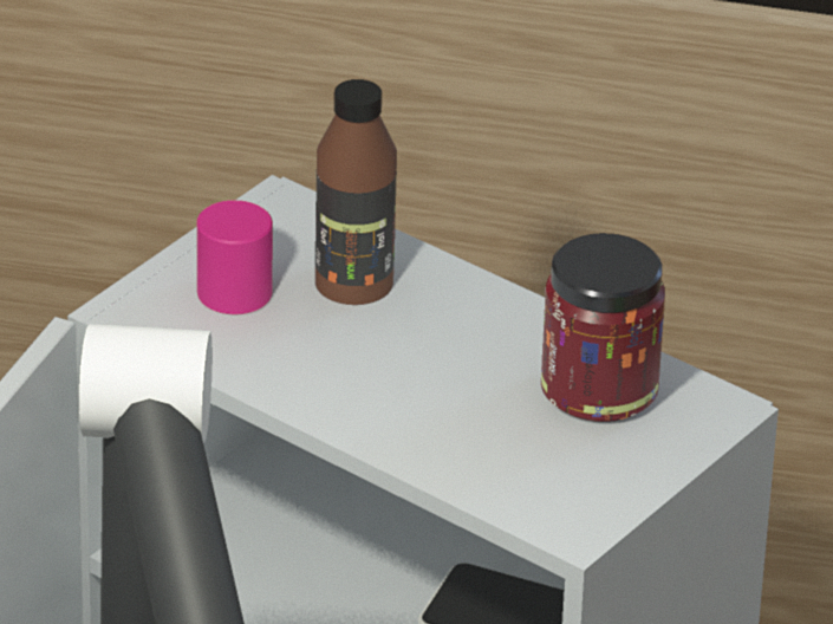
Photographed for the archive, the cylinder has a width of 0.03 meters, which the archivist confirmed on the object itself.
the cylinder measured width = 0.03 meters
